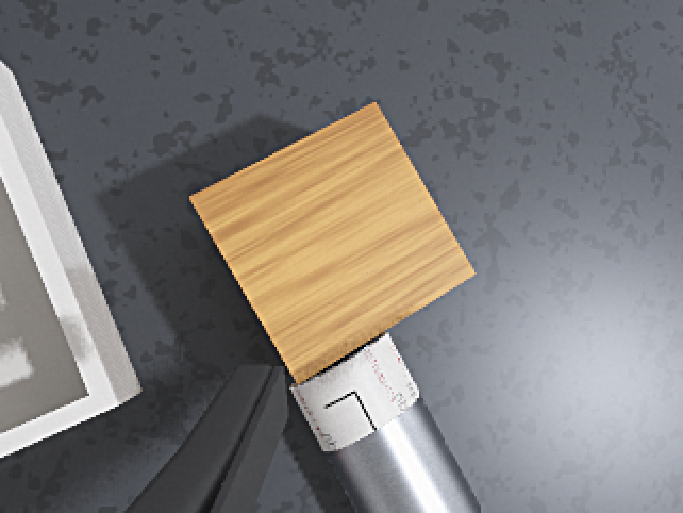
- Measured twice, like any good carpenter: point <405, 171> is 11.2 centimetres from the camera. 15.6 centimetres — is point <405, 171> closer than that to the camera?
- Yes
